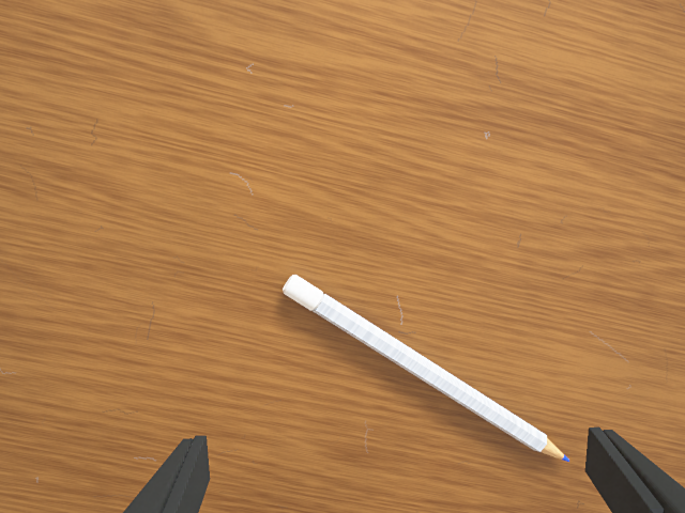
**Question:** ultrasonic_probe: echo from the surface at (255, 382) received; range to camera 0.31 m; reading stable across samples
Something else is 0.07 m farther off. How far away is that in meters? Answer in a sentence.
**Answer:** That would be 0.38 m.

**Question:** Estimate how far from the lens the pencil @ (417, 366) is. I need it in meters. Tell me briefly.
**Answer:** Depth: 0.302 m.

